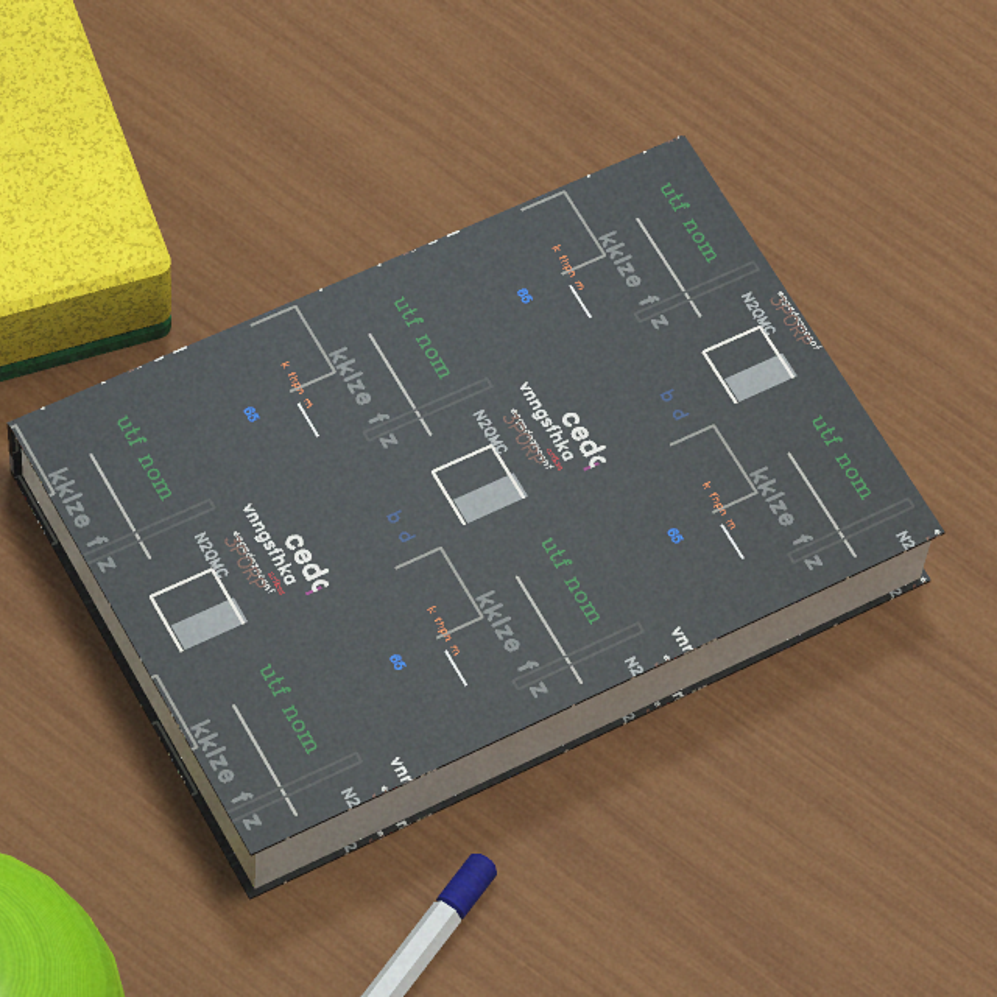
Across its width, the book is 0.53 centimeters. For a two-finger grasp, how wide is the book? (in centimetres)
I think there's been a mix-up: it looks like 12.3 centimeters, not 0.53 centimeters.
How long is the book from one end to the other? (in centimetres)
17.8 centimeters
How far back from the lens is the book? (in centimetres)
104.9 centimeters
